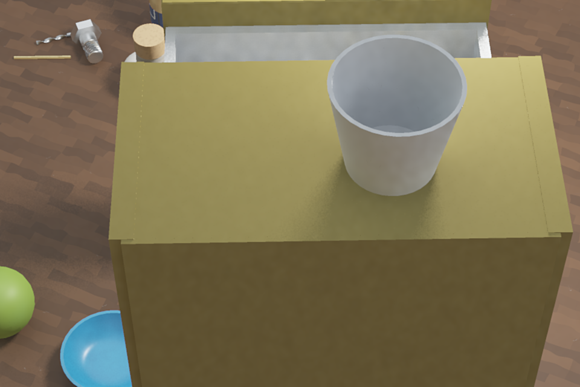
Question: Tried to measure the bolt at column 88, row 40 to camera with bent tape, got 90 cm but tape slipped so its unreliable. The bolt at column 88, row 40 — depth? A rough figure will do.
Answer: 172 cm from the camera.

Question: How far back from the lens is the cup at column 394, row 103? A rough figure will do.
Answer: It's 100 cm away.

